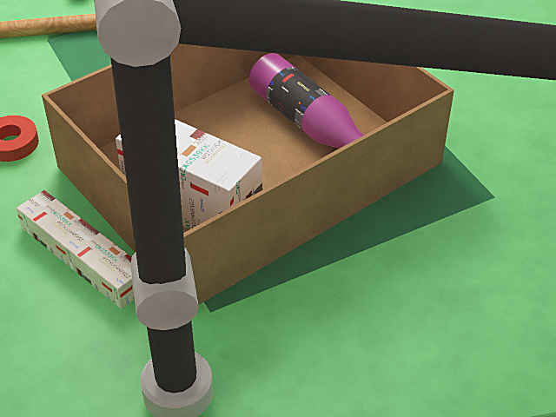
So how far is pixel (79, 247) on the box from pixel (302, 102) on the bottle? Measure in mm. 351 millimeters.
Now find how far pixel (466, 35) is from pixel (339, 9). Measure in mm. 100 millimeters.
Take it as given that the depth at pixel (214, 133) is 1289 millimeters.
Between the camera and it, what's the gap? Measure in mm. 1289 millimeters.
